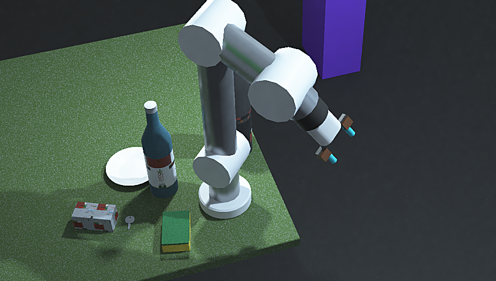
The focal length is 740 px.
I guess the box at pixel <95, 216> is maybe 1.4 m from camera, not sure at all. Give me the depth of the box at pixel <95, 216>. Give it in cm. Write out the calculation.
True size ≈ 11.5 cm
Opposite edges: (72, 214), (117, 218)
Size in pixels = √((117 - 72)² + (218 - 214)²) = 45 px
Distance from the camera = focal length × true size / size in pixels = 740 × 11.5 / 45 = 189.1 cm
